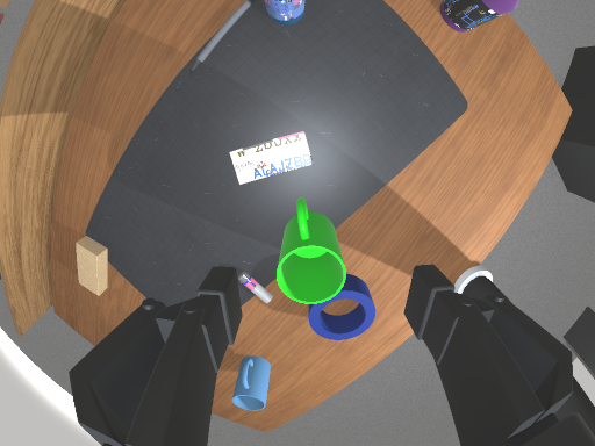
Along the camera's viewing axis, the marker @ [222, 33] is 272 millimetres out.
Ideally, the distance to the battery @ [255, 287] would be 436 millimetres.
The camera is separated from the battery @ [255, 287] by 404 millimetres.
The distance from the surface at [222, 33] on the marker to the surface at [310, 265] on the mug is 360 millimetres.
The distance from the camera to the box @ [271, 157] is 322 millimetres.
